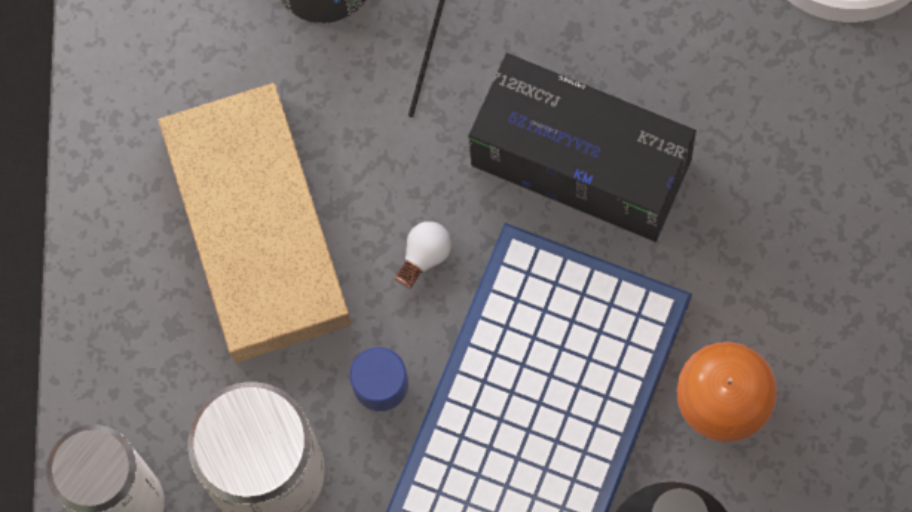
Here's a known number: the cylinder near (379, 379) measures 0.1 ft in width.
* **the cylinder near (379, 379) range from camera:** 5.3 ft
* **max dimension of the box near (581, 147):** 0.4 ft
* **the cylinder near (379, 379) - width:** 0.1 ft
